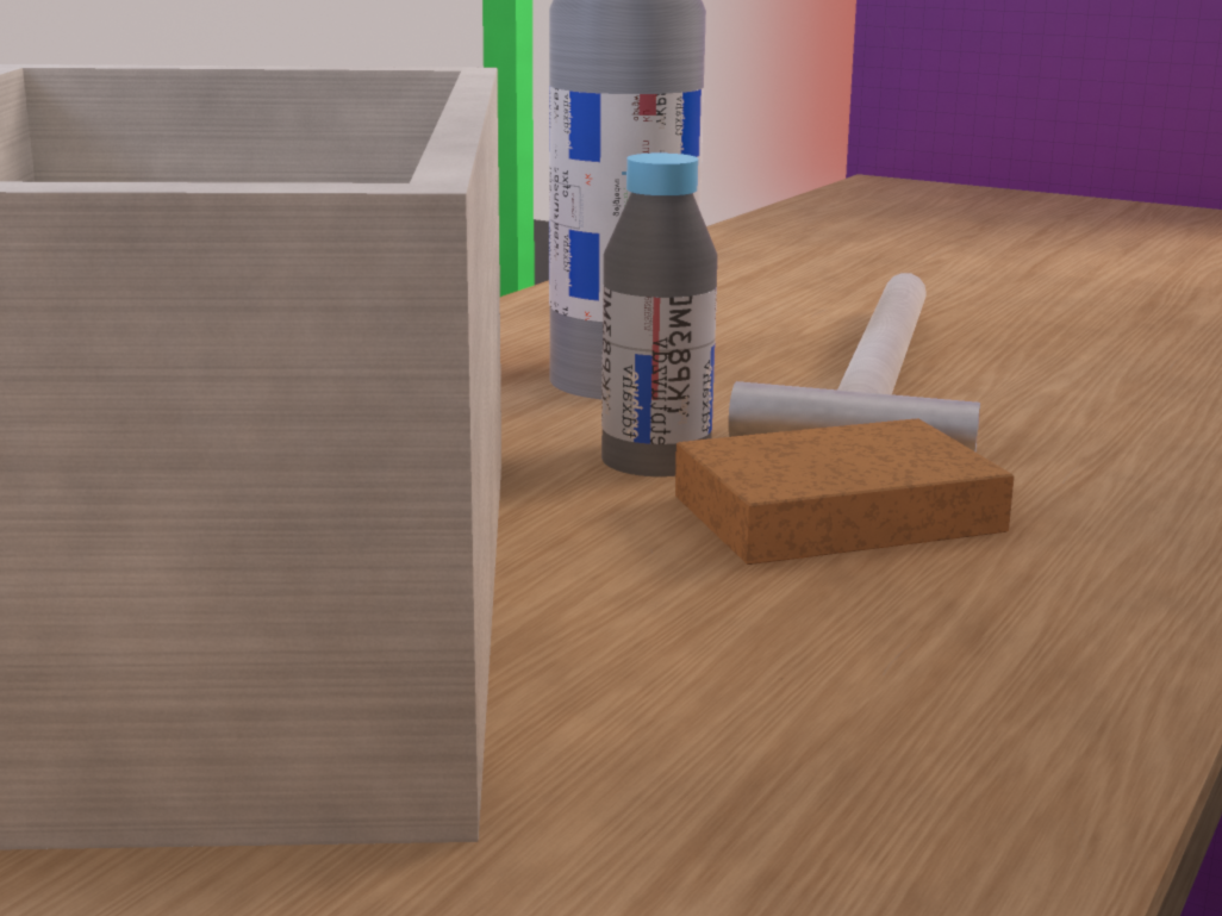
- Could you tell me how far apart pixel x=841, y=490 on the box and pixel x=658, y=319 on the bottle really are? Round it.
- Roughly 5 inches.
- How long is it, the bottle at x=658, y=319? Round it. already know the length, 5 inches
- 5 inches.
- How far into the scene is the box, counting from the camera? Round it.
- Roughly 22 inches.
